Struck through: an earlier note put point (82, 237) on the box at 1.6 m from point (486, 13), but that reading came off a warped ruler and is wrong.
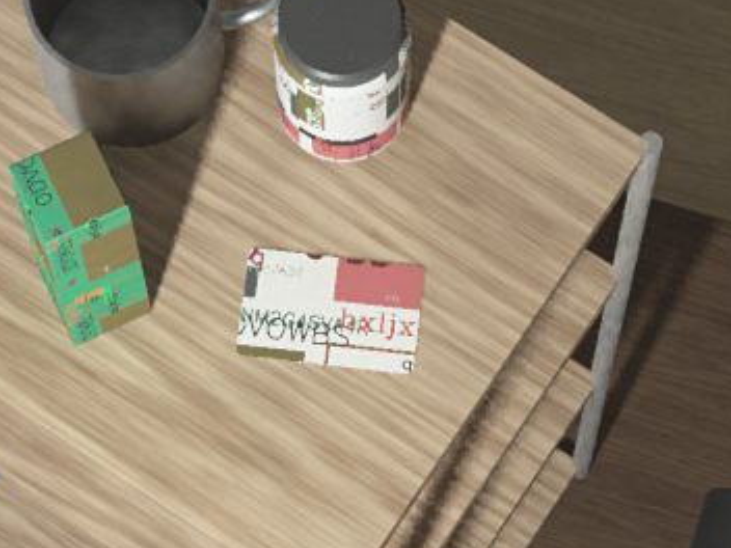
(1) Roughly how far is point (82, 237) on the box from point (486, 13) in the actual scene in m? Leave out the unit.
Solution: 1.62
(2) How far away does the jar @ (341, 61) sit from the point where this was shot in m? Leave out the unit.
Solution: 1.76
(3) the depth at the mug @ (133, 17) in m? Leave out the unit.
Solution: 1.89
